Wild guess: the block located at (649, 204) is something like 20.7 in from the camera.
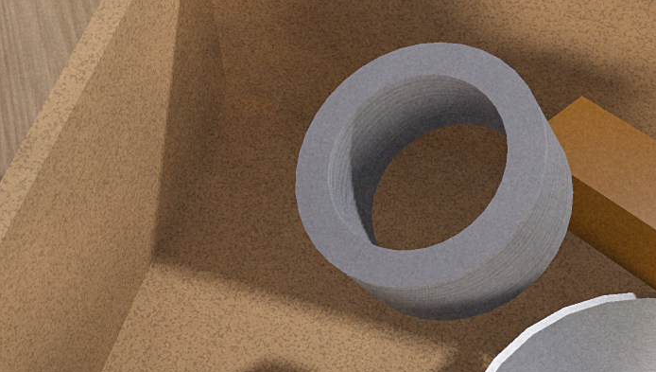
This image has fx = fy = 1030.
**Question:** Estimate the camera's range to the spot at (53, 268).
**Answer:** ~17.6 in.

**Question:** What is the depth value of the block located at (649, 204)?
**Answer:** ~16.5 in.

